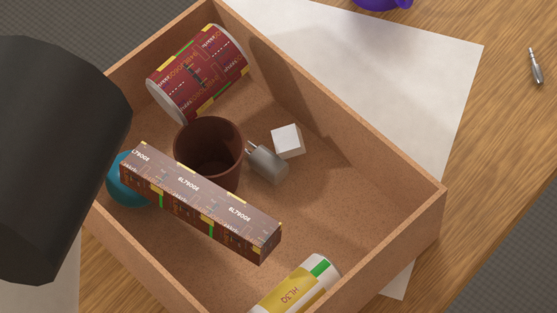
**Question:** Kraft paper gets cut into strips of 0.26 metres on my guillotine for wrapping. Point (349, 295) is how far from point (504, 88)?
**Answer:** 0.39 metres

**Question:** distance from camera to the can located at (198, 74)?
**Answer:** 1.39 metres

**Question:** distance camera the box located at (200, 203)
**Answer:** 1.35 metres

